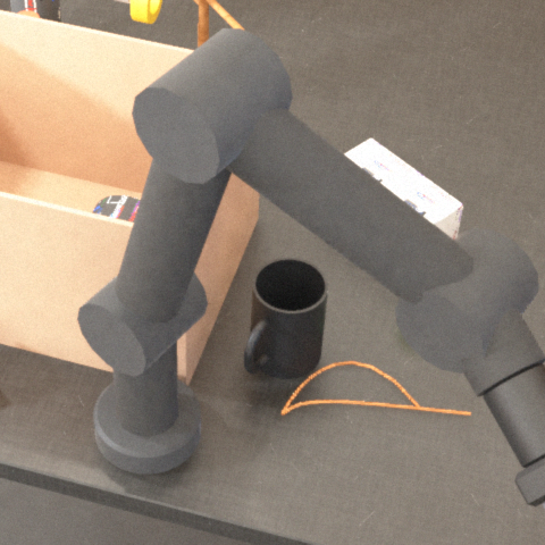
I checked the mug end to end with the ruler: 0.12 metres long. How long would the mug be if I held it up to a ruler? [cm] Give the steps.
Actual size ≈ 12.0 cm, as given
No estimate is needed, so the answer is 12.0 cm.
